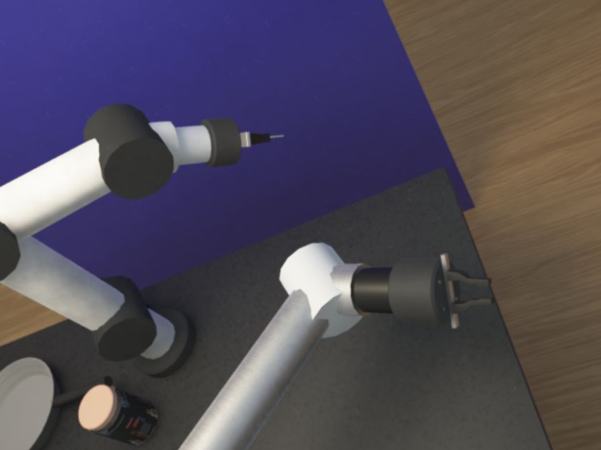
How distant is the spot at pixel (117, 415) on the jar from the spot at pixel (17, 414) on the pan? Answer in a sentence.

As the crow flies, the spot at pixel (17, 414) on the pan to the spot at pixel (117, 415) on the jar is 41.2 centimeters.

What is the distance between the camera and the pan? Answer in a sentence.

The z-distance from the camera to the pan is 131.8 centimeters.

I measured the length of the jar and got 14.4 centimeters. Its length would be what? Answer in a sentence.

The true length of the jar, not its pixel size, is 14.4 centimeters.

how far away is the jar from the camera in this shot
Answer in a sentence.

The camera is separated from the jar by 104.9 centimeters.

